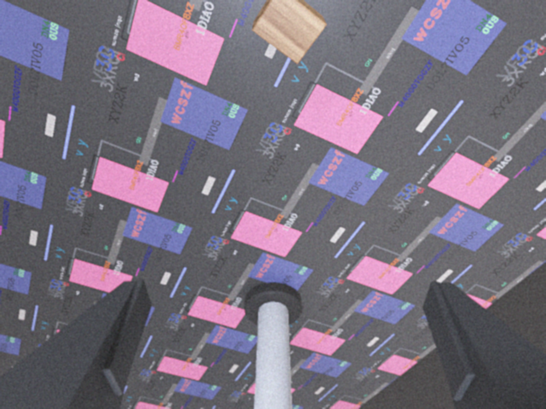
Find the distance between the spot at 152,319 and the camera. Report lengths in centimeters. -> 64 cm.
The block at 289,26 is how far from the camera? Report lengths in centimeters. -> 33.4 cm.
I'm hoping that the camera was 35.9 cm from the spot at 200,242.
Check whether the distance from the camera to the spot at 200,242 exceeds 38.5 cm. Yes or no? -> Yes.
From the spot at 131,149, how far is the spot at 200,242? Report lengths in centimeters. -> 15.8 cm.
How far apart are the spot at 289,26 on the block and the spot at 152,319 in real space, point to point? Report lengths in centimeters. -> 50.8 cm.
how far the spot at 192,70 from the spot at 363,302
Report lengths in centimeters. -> 42.8 cm.
